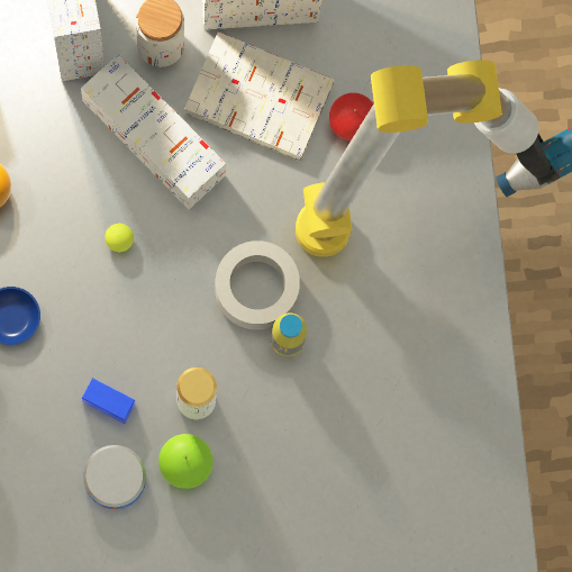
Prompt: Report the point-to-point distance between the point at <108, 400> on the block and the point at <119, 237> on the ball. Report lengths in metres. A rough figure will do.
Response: 0.2 meters

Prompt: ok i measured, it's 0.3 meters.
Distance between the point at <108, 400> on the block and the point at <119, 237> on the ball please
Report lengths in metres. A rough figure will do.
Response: 0.3 meters

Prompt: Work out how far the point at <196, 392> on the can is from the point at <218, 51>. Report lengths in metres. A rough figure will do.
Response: 0.7 meters

